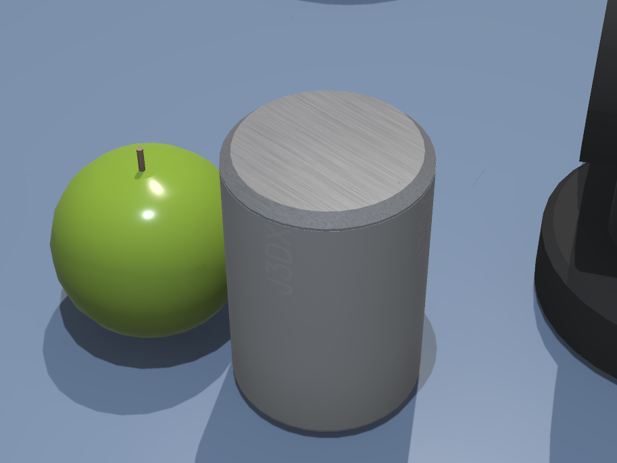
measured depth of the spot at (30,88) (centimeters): 64.6
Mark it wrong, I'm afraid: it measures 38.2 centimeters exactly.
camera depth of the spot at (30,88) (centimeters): 38.2
